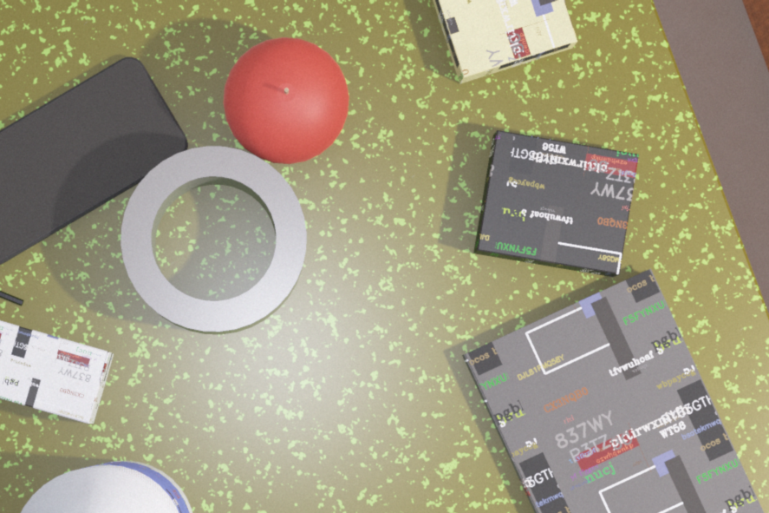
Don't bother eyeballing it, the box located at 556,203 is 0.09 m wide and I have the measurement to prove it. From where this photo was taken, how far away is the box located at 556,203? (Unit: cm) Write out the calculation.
Physical size ≈ 9.0 cm, as given
Edges: (484, 191), (629, 216)
Size in the image = sqrt((629 - 484)^2 + (216 - 191)^2) = 147 px
Focal length ≈ 2270 px
Distance = focal length * physical size / size in the image = 2270 * 9.0 / 147 = 139.0 cm
